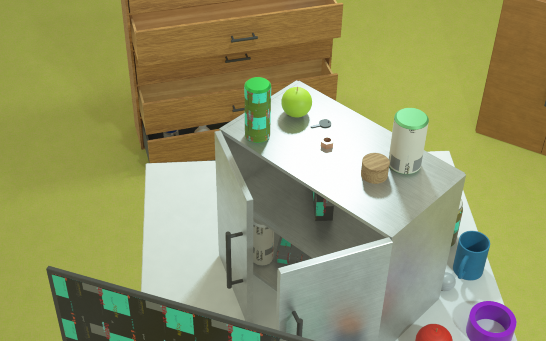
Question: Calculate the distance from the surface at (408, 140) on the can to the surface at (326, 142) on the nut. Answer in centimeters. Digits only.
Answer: 20

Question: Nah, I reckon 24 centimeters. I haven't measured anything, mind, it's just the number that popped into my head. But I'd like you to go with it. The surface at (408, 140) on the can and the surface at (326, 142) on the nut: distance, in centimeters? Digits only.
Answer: 20

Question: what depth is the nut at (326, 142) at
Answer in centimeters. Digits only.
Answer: 182

